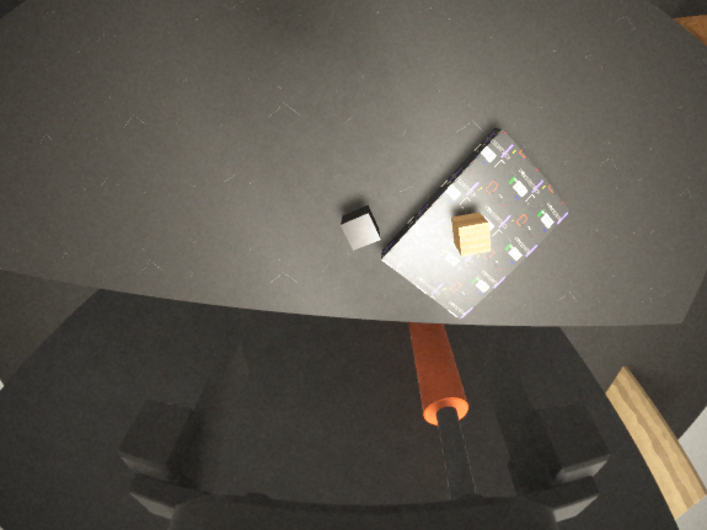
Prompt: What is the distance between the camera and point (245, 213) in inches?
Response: 16.8

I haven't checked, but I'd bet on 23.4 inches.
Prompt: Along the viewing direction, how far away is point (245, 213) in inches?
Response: 16.8

